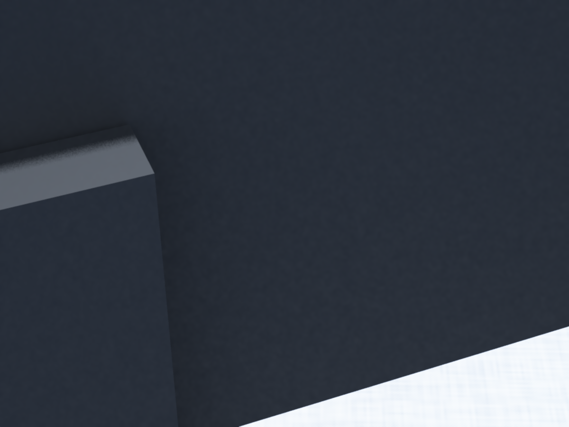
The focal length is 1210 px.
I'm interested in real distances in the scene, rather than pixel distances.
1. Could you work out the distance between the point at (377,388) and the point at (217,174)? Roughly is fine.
~30 centimetres
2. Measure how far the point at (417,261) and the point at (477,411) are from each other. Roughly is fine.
~22 centimetres
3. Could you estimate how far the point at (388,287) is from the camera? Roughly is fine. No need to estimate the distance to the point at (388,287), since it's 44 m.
That 44 m doesn't fit this picture. I'd estimate 44 centimetres.
